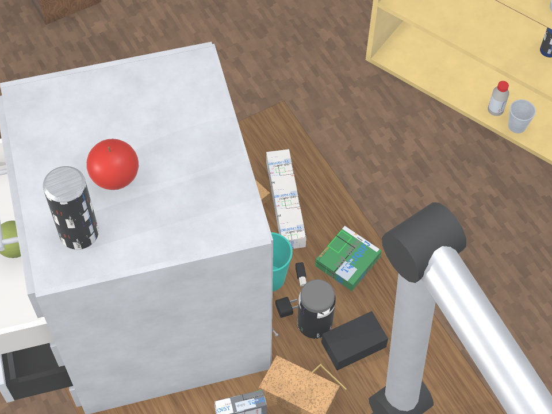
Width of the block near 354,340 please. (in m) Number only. 0.07
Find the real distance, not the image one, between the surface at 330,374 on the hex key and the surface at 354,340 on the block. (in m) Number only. 0.07
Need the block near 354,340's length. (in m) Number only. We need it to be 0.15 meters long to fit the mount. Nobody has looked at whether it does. 0.1
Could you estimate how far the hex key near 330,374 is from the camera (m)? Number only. 1.85
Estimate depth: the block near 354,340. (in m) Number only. 1.85
